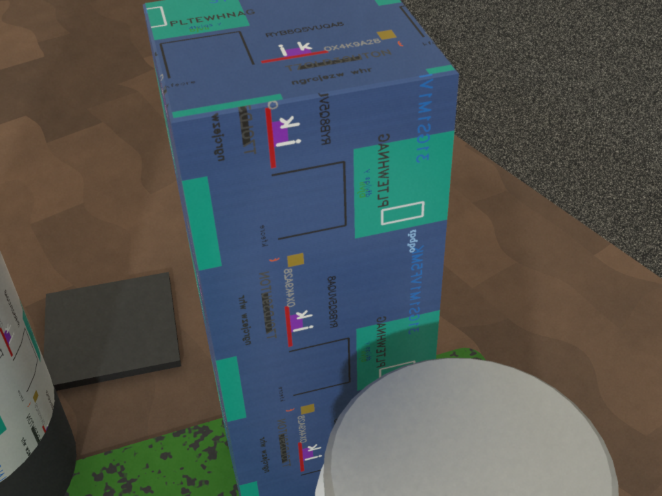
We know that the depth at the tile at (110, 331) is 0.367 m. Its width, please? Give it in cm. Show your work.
Distance from the camera ~ 36.7 cm (given)
Endpoints: (44, 343), (174, 320)
Size in the image = sqrt((174 - 44)**2 + (343 - 320)**2) = 132 px
Focal length ~ 820 px
Real size = distance from the camera * size in the image / focal length = 36.7 * 132 / 820 = 5.9 cm
